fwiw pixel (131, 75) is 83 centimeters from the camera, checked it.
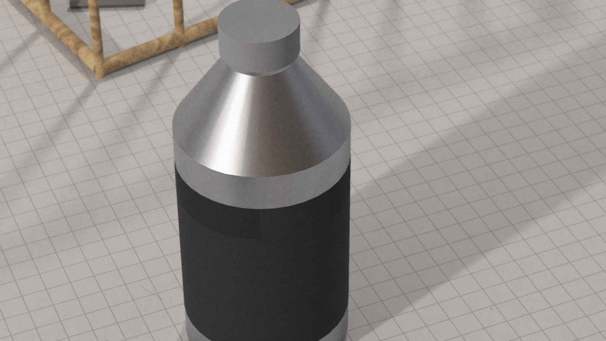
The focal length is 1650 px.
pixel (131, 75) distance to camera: 83 centimeters
